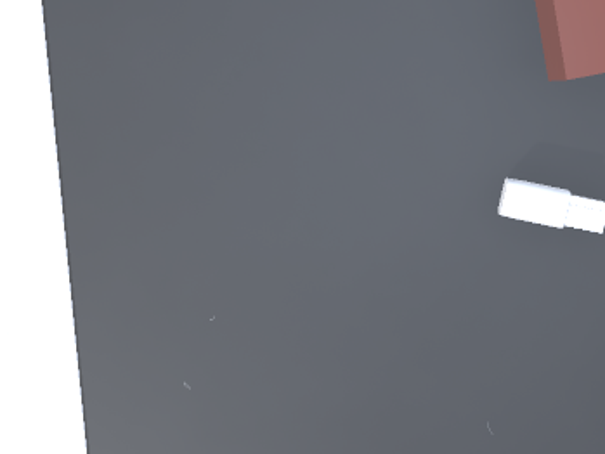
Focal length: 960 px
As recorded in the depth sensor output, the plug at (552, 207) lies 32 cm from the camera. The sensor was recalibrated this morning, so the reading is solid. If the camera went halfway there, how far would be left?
16 cm
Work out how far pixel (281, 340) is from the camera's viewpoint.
roughly 34.9 cm
